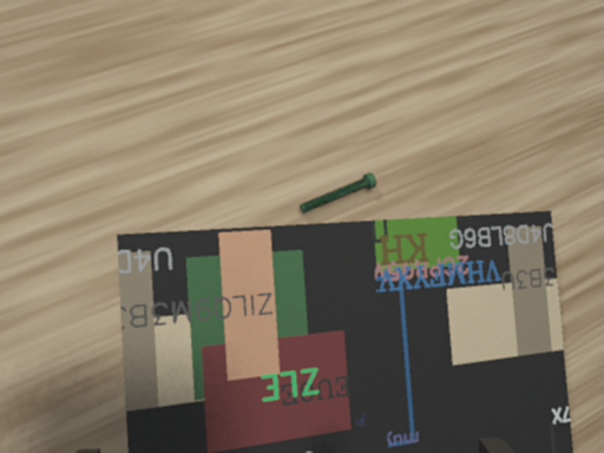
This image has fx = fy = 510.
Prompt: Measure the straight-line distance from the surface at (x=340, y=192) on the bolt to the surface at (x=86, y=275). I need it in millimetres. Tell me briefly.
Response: That's roughly 94 mm.

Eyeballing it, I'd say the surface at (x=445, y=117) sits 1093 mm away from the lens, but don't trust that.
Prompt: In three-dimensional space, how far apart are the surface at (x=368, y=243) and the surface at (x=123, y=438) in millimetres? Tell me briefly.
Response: Around 108 mm, point to point.

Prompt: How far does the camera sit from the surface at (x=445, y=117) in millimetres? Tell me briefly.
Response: About 211 mm.

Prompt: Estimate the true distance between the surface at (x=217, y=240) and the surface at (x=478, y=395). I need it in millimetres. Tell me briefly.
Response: Roughly 115 mm.

